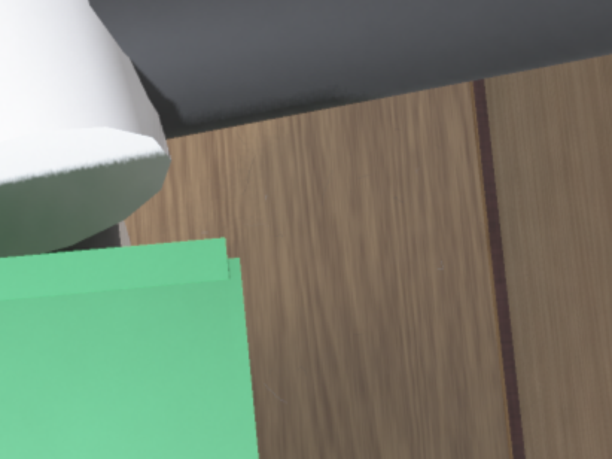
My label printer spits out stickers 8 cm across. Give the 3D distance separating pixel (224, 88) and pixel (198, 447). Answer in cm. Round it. 14
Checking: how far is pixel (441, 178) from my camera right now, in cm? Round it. 117
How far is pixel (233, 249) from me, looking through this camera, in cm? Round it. 116
